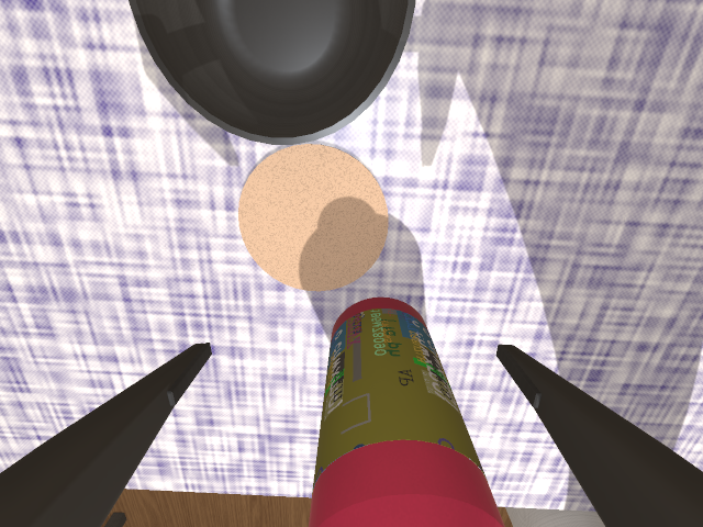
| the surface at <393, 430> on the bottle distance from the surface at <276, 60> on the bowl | 17.4 cm |
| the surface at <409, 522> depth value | 8.6 cm |
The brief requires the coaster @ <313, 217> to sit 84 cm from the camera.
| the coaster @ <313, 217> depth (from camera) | 18 cm |
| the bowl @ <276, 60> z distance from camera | 15.1 cm |
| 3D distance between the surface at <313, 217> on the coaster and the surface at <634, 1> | 18.8 cm |
